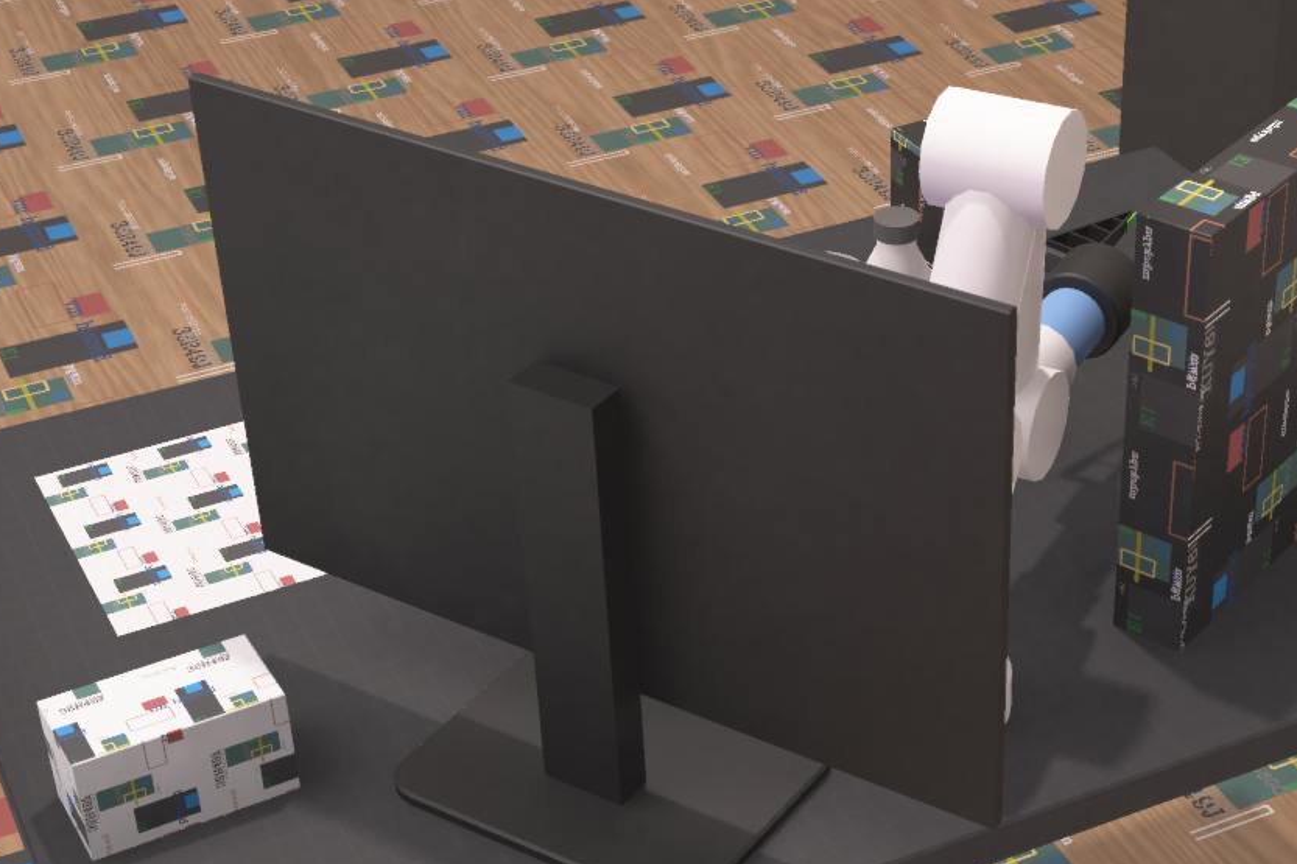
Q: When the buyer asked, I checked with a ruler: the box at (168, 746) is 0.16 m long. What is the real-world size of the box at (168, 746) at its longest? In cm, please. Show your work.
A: Real size ≈ 16.0 cm (from the question)
Answer: 16.0 cm
